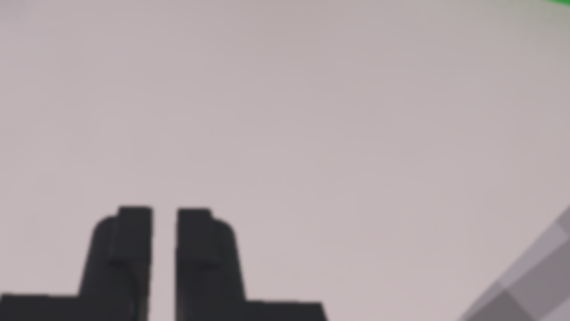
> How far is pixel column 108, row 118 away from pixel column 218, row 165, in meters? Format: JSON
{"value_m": 0.038}
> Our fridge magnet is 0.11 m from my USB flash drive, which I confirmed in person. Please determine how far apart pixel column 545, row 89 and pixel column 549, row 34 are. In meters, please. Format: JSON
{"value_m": 0.017}
